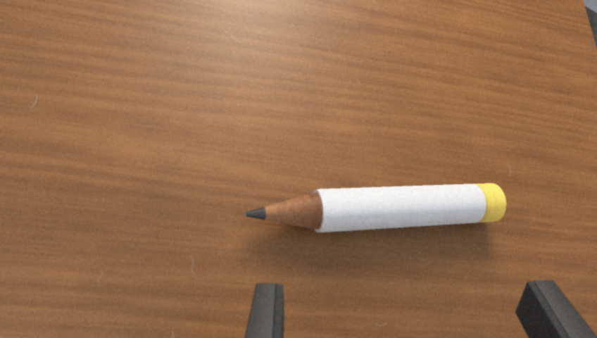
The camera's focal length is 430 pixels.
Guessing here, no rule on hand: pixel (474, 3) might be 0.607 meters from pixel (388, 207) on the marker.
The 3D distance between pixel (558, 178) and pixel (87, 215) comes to 0.22 meters.
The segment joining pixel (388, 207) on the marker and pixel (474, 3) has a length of 0.156 meters.
